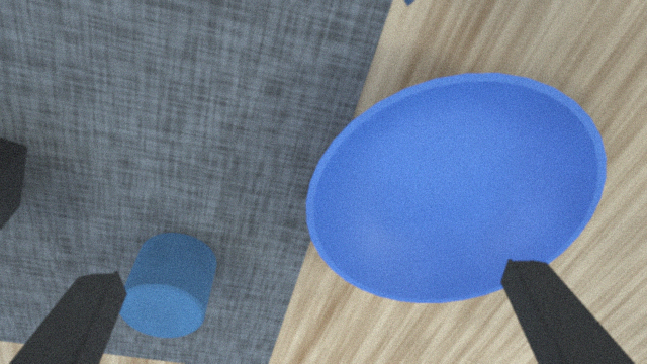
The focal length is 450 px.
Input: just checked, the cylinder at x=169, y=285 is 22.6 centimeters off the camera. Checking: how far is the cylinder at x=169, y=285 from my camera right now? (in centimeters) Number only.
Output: 22.6
